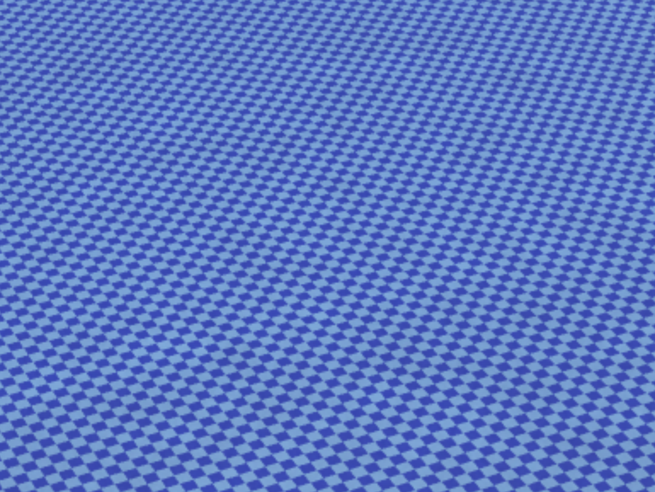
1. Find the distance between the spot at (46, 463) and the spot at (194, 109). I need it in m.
Close to 0.69 m.
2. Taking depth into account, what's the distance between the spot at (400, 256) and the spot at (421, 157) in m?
Close to 0.21 m.
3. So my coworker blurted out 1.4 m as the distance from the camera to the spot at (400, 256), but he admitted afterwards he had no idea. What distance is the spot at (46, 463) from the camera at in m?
Roughly 2.1 m.
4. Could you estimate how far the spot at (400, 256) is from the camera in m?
It's 2.39 m away.
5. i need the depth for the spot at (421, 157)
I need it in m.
Close to 2.57 m.
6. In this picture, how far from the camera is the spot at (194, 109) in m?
Somewhere near 2.67 m.
